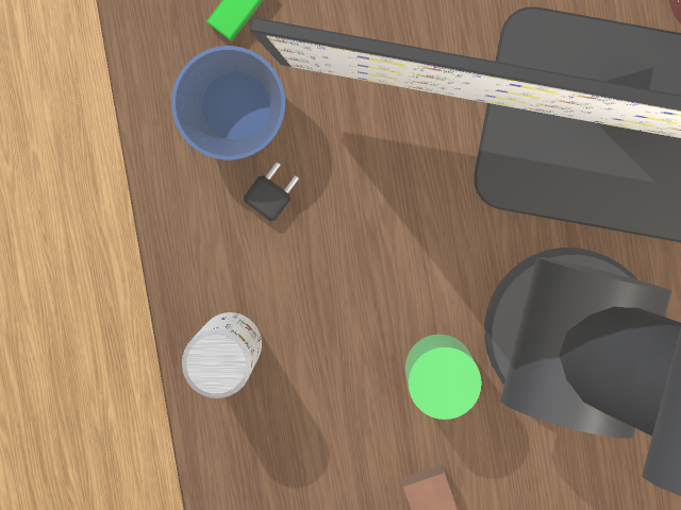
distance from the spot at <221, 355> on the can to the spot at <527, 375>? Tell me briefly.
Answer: Around 231mm, point to point.
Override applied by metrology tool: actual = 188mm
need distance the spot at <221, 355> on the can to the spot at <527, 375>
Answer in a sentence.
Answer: The answer is 188mm.
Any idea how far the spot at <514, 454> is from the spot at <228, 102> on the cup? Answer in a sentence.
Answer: It comes to 311mm.
